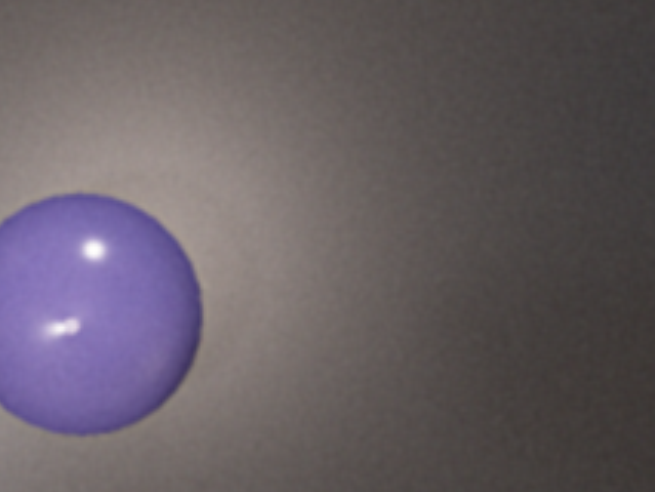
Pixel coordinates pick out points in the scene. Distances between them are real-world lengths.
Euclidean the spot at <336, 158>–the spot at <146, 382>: 10.1 centimeters
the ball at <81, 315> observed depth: 22.5 centimeters
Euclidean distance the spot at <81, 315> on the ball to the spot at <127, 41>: 10.3 centimeters
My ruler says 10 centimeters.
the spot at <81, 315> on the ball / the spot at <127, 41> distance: 10 centimeters
